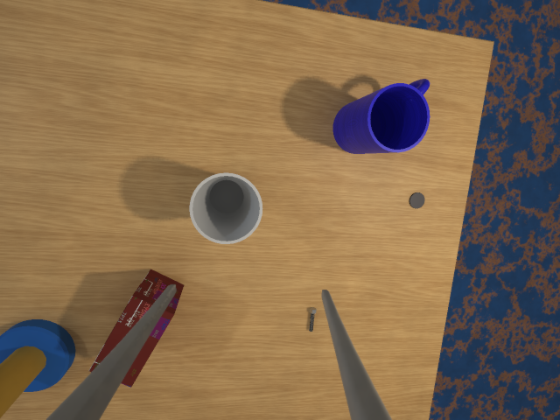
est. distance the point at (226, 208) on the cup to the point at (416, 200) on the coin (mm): 277
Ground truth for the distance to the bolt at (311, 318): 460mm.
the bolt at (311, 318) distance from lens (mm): 460
